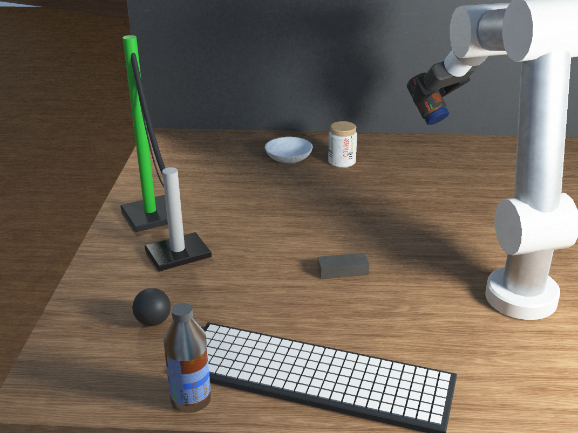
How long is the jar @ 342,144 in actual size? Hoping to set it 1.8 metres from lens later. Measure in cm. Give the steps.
Distance from the camera ≈ 181.5 cm
Edge pixels: (342, 167), (343, 121)
Span in pixels = √((343 − 342)² + (167 − 121)²) = 46 px
Focal length ≈ 740 px
Physical span = distance from the camera × span in pixels / focal length = 181.5 × 46 / 740 = 11.3 cm
